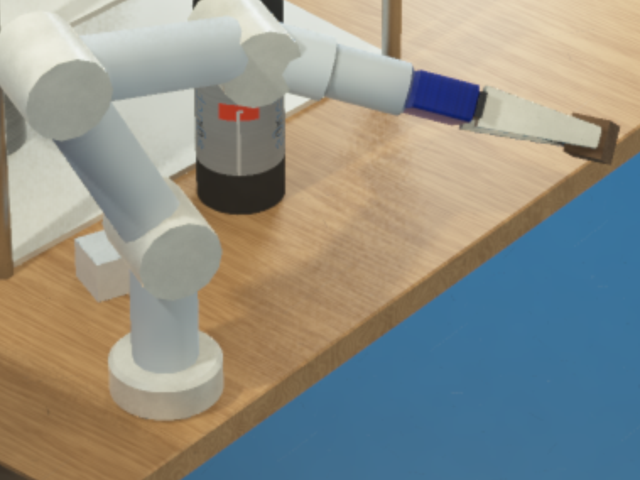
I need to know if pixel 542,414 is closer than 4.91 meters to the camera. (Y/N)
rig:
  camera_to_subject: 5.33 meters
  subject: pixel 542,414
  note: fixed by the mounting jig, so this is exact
N.
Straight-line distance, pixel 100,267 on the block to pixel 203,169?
Roughly 0.19 meters.
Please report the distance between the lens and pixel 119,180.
Roughly 3.75 meters.
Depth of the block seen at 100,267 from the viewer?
Roughly 4.03 meters.
